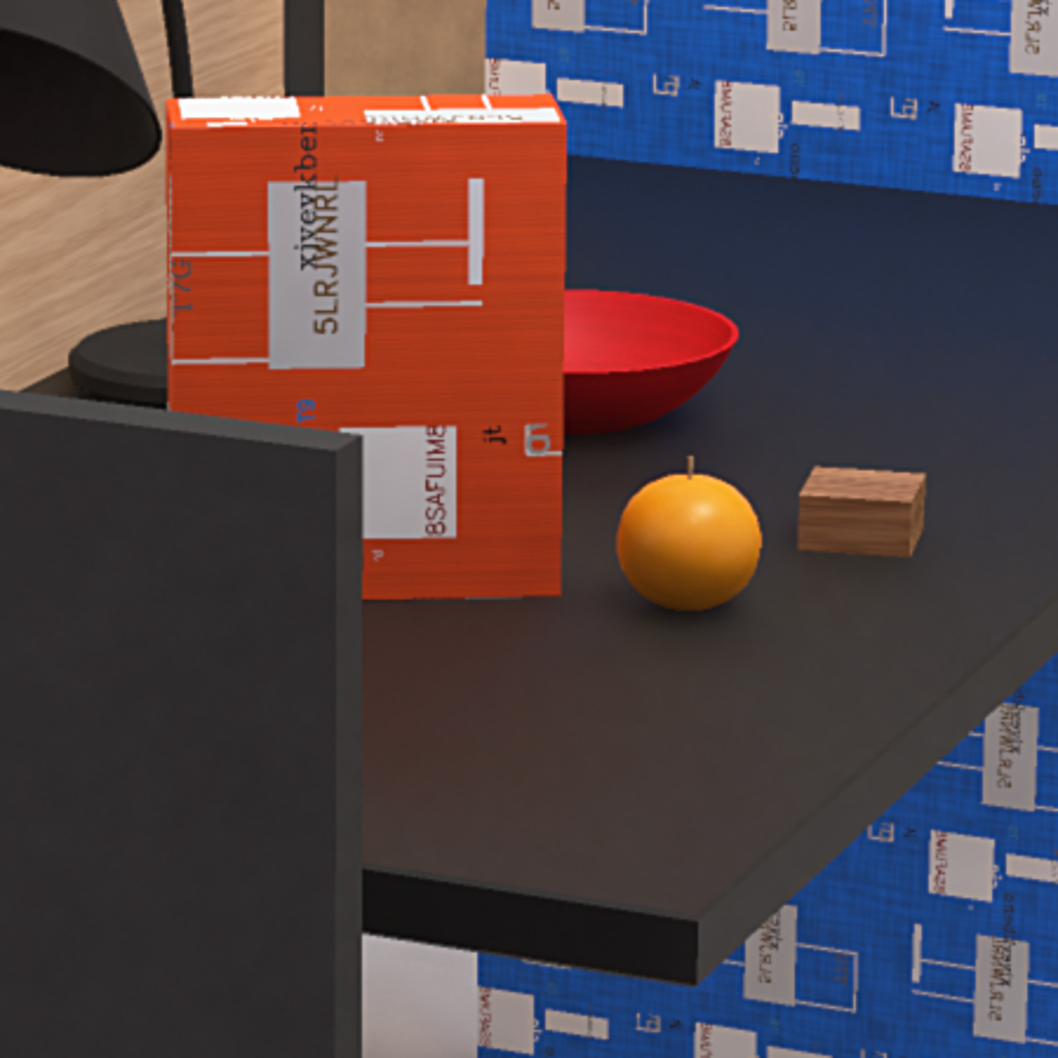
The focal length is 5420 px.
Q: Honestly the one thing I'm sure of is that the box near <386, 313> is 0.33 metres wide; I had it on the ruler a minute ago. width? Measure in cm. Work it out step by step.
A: Real size ~ 33.0 cm (as stated)
Answer: 33.0 cm
